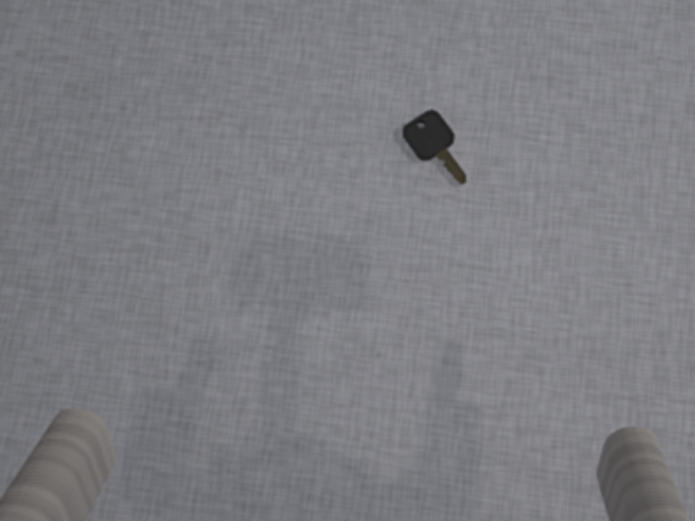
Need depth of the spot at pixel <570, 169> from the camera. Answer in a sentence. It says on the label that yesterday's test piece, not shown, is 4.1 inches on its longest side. Along the camera's viewing axis, the spot at pixel <570, 169> is 12.3 inches out.
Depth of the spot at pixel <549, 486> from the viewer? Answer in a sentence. The camera sees the spot at pixel <549, 486> at a depth of 11.3 inches.
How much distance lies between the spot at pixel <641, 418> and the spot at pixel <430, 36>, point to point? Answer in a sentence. As the crow flies, the spot at pixel <641, 418> to the spot at pixel <430, 36> is 8.8 inches.
